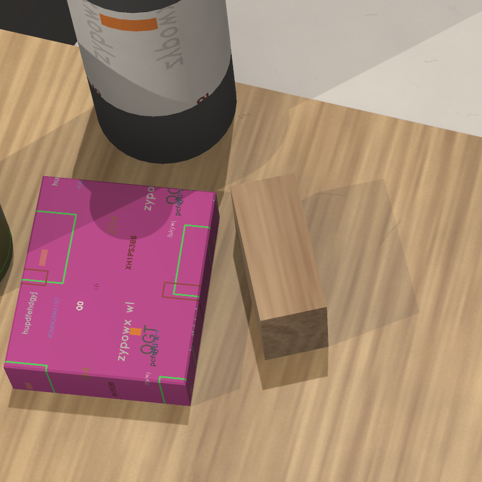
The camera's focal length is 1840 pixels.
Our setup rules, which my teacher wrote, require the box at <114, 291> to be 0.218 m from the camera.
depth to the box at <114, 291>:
0.72 m
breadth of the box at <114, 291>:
0.073 m
